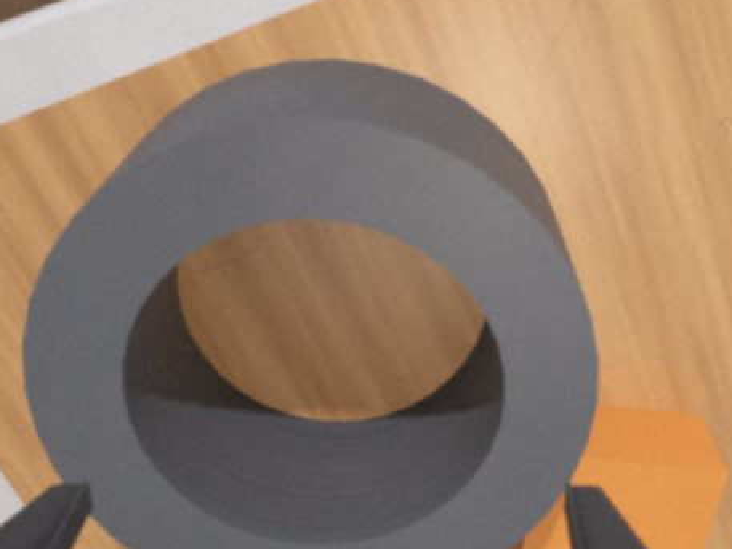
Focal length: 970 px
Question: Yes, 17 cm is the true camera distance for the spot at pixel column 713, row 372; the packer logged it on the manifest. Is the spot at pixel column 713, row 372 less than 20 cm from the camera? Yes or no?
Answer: yes

